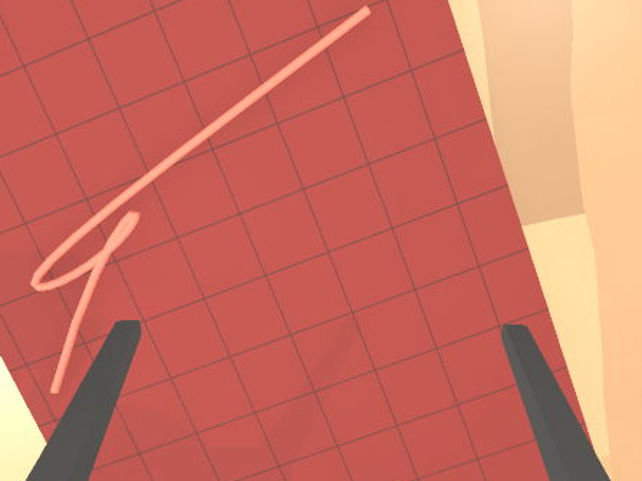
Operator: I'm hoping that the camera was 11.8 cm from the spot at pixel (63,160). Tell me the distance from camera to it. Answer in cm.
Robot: 26 cm
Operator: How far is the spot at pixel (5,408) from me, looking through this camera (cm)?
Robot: 28.8 cm
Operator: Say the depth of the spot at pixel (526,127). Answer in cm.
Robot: 25.6 cm
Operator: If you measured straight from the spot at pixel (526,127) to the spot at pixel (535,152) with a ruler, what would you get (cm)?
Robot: 1.2 cm
